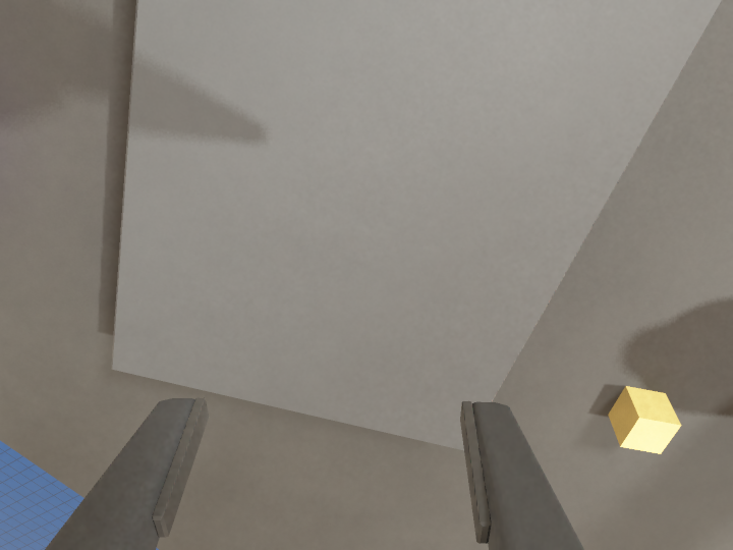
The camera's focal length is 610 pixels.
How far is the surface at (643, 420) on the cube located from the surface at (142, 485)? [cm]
24 cm
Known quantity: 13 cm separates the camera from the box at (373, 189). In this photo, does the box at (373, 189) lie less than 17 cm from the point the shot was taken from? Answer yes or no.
Yes
